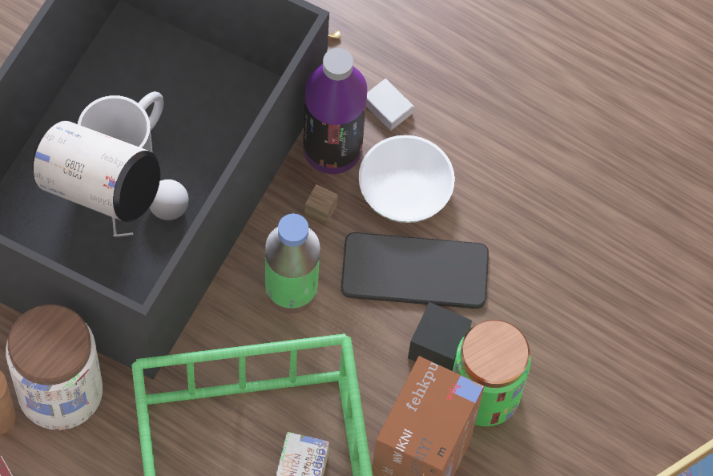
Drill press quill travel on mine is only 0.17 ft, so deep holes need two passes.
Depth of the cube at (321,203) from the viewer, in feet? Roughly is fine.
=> 8
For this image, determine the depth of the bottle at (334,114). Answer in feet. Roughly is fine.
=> 7
